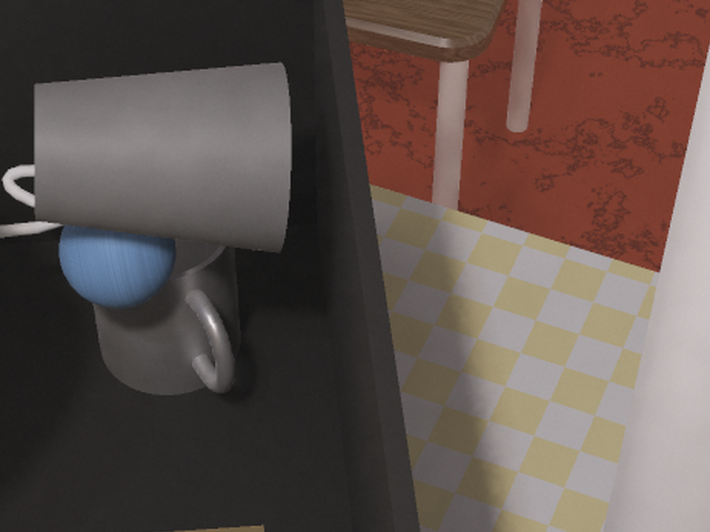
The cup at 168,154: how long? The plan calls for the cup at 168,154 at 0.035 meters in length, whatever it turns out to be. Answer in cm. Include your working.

Depth ≈ 78.3 cm
Opposite edges: (34, 157), (289, 157)
Apparent span = 289 - 34 = 255 px
Focal length ≈ 1760 px
True span = depth × apparent span / focal length = 78.3 × 255 / 1760 = 11.3 cm
